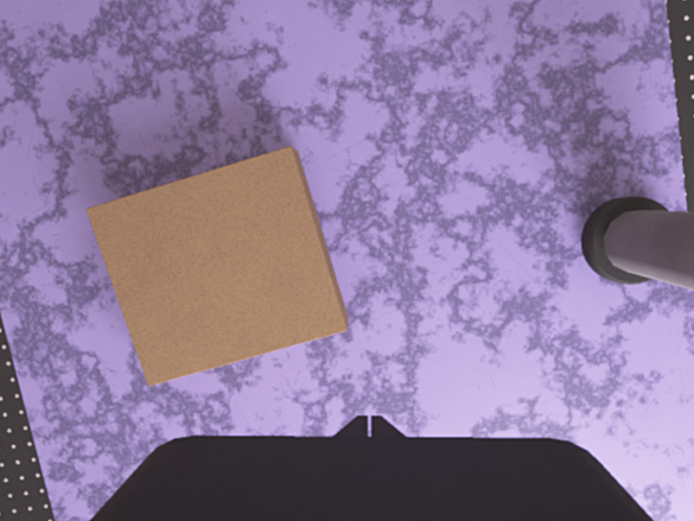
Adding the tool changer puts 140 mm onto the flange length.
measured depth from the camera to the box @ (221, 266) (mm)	445
